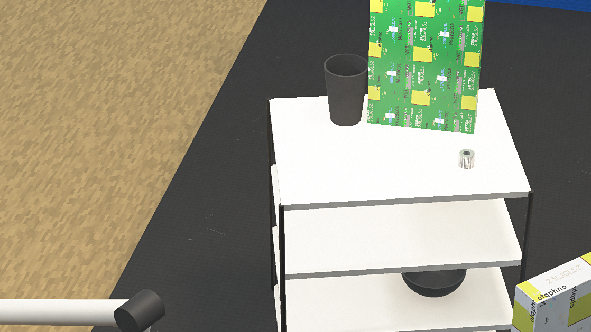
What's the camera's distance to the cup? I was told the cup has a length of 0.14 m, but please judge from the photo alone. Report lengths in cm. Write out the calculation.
Physical size ≈ 12.3 cm
Endpoints: (345, 54), (345, 126)
Size in the image = 126 − 54 = 72 px
Focal length ≈ 1390 px
Depth = focal length × physical size / size in the image = 1390 × 12.3 / 72 = 237.5 cm
